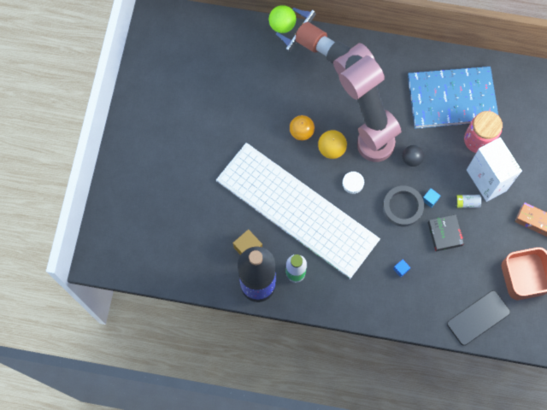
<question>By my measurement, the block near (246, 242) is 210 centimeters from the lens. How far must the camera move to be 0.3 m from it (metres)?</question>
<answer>1.8 m.</answer>
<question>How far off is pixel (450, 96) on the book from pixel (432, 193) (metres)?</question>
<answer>Roughly 0.24 m.</answer>
